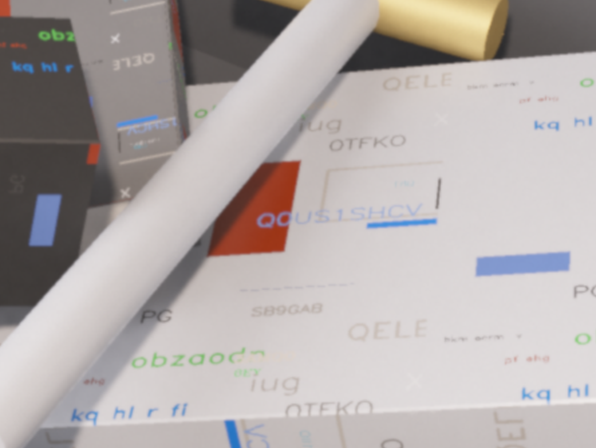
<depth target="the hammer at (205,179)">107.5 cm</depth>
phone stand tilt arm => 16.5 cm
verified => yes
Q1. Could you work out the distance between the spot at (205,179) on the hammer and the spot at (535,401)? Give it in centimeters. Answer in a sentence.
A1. I get 18.2 cm.

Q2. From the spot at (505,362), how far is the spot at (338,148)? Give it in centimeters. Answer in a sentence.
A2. I get 19.4 cm.

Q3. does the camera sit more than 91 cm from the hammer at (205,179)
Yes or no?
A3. yes

